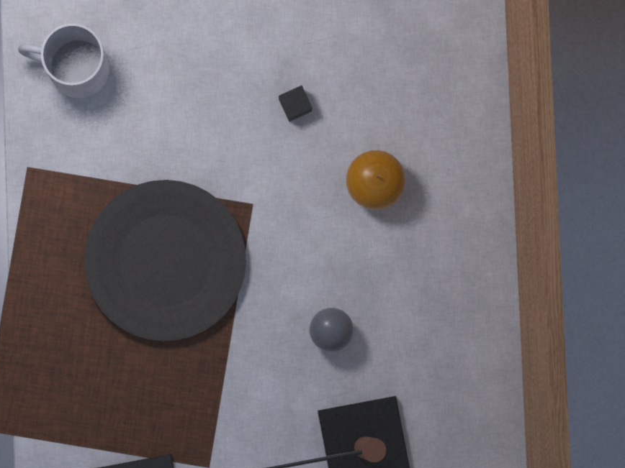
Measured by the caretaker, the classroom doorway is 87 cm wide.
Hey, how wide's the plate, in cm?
21 cm.
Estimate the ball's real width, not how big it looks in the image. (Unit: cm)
6 cm.
